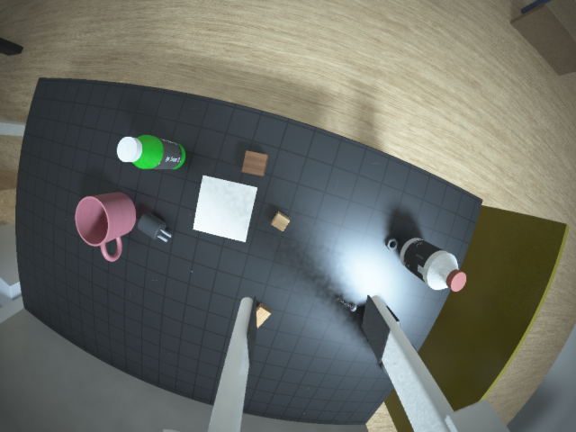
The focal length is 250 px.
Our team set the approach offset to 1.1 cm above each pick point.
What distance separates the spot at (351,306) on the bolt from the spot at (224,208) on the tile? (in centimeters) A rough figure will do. 29 cm.
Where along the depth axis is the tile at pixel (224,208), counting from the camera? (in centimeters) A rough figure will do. 40 cm.
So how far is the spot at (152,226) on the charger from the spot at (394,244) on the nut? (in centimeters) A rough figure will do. 42 cm.
